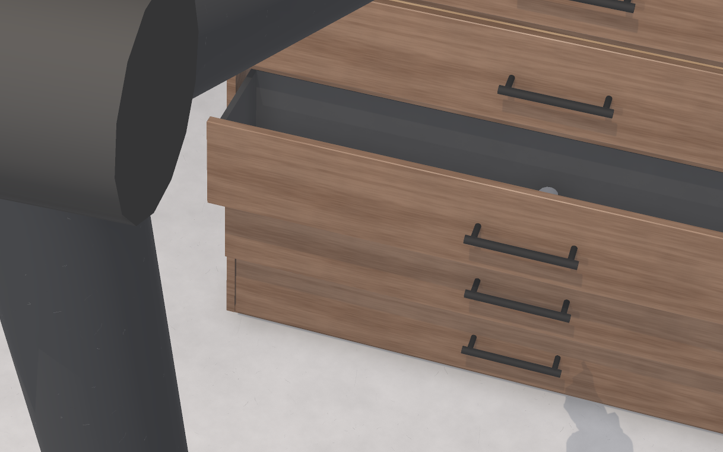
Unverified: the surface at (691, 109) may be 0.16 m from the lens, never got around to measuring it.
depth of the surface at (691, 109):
1.841 m
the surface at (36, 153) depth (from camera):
0.333 m
